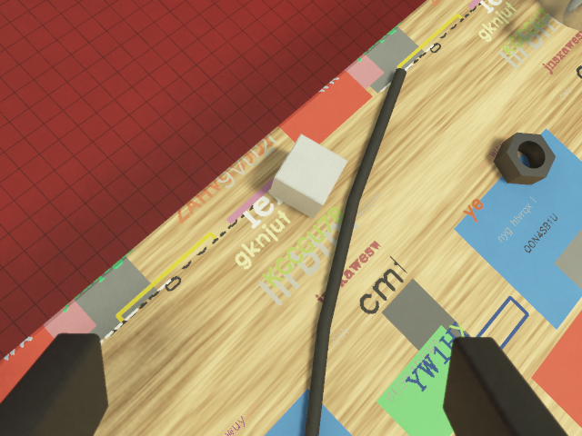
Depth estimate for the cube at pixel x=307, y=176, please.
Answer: 22.1 cm.
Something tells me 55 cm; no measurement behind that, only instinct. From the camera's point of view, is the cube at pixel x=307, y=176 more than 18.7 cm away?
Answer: Yes.
